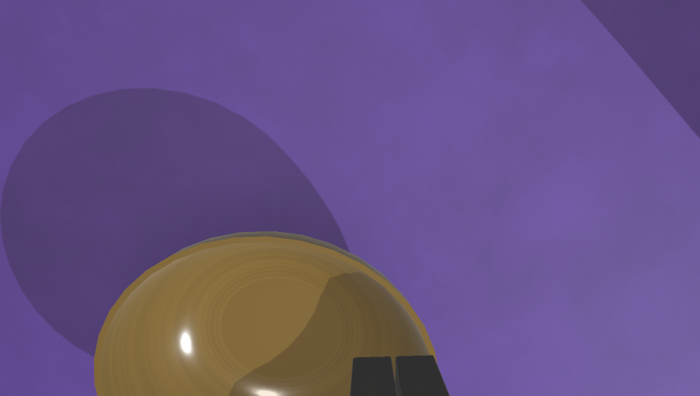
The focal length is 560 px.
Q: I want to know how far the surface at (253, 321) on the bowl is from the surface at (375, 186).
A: Approx. 108 mm
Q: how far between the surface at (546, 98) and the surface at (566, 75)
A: Approx. 15 mm
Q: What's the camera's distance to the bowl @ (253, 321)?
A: Approx. 325 mm
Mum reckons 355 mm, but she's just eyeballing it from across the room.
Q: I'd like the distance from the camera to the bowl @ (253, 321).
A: Approx. 325 mm
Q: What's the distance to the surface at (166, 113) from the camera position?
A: Approx. 285 mm
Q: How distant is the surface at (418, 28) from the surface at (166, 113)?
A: Approx. 134 mm
